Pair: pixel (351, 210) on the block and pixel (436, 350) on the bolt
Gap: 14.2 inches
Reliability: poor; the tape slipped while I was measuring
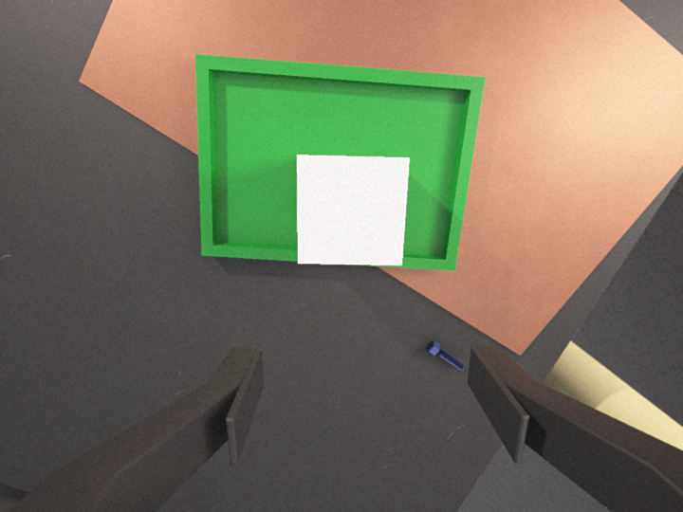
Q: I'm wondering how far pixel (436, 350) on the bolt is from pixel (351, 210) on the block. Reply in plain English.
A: It's about 5.6 inches.
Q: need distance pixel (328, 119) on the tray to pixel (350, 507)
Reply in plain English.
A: That's roughly 12.8 inches.
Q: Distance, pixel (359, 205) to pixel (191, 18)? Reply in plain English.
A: Around 6.2 inches.
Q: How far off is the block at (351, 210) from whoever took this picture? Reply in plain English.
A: It's 7.4 inches away.
